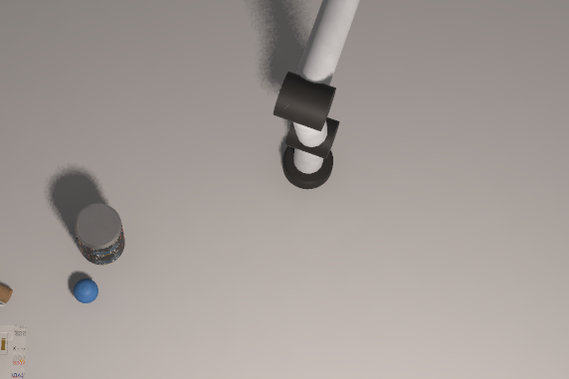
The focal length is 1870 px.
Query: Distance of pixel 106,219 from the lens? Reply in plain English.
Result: About 2.91 metres from the camera.
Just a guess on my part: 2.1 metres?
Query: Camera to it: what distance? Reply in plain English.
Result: Maybe 2.91 metres.
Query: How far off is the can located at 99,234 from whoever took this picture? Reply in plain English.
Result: Roughly 2.9 metres.
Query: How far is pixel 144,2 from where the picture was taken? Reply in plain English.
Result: Depth: 3.13 metres.
